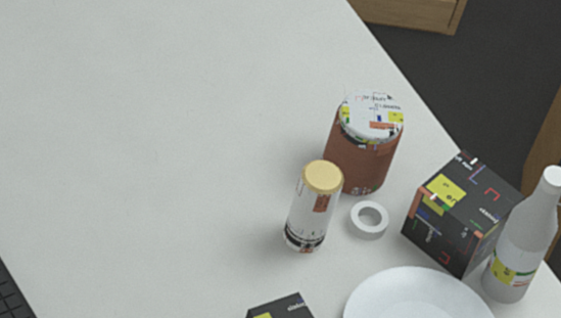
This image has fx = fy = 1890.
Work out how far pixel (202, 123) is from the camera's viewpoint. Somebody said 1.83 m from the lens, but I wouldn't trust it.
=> about 2.51 m
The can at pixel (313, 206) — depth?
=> about 2.32 m
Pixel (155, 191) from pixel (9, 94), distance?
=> about 0.24 m
